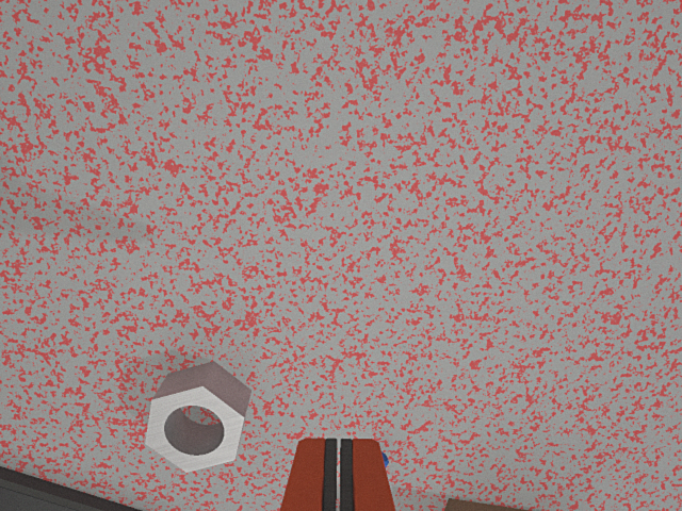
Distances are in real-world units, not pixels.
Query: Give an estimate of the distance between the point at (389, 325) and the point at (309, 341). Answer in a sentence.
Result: A straight line from the point at (389, 325) to the point at (309, 341) would be 3 centimetres long.
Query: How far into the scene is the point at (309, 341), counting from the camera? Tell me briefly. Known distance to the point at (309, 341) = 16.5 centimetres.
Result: The point at (309, 341) sits 16.5 centimetres from the camera.
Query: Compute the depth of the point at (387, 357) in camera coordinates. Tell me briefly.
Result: The camera depth at the point at (387, 357) is 16.8 centimetres.
